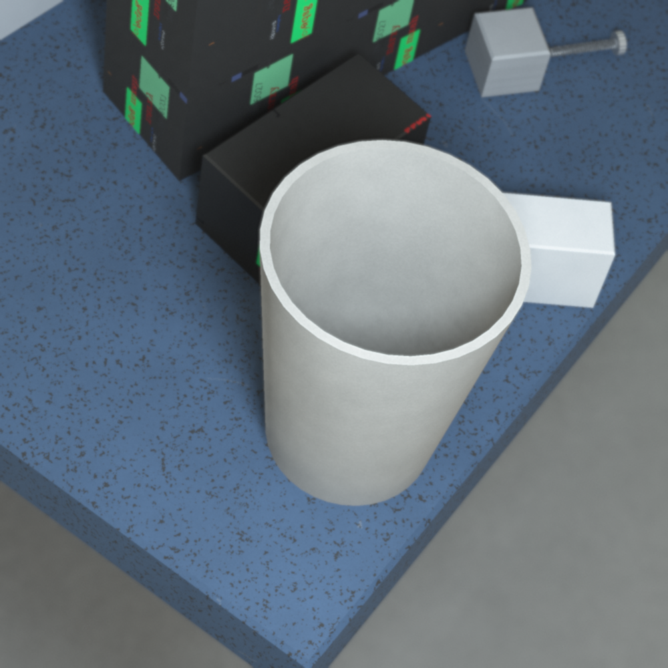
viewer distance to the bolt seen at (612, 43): 80.1 cm.
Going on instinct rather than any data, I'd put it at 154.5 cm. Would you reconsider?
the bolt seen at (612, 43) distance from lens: 80.1 cm.
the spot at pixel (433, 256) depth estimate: 65.6 cm.
